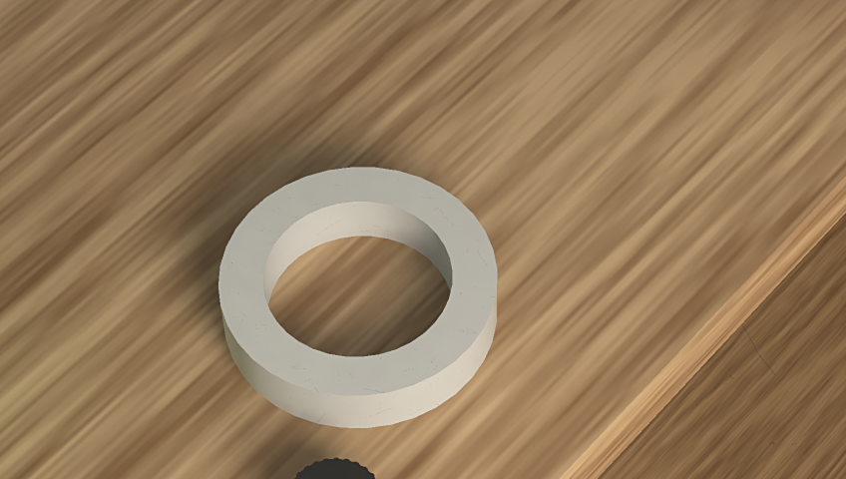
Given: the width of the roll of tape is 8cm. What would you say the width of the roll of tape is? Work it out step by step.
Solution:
Physical size = 8.0 cm, as given
No estimate is needed, so the answer is 8.0 cm.
